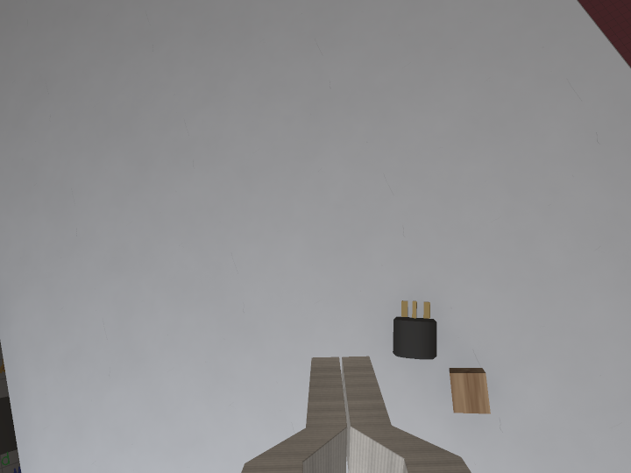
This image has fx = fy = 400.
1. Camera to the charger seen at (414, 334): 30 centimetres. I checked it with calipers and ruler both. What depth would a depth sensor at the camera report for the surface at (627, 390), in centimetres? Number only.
27.8
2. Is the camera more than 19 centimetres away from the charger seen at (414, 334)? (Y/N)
Y
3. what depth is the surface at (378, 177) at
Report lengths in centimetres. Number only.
35.9
